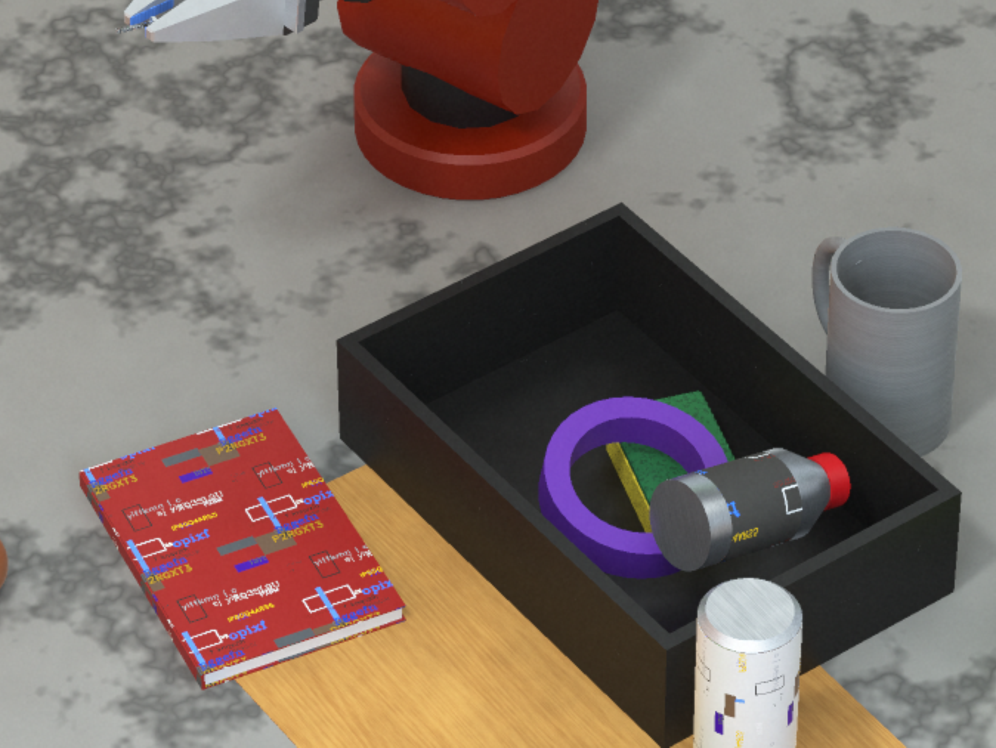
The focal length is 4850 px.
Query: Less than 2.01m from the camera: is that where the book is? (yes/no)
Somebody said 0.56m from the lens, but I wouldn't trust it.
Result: No
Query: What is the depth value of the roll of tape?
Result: About 2.66m
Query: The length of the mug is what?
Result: About 0.11m
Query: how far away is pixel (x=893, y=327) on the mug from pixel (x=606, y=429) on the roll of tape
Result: About 0.17m
